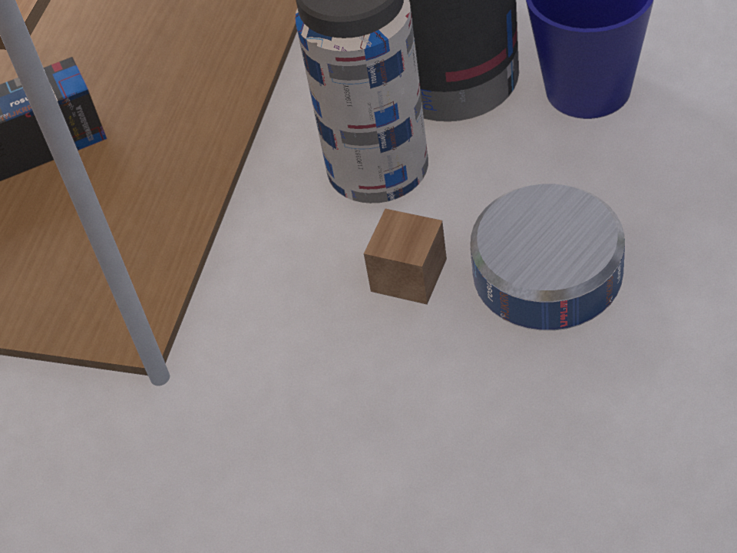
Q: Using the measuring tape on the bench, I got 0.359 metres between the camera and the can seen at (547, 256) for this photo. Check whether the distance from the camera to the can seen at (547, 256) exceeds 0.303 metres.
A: Yes.
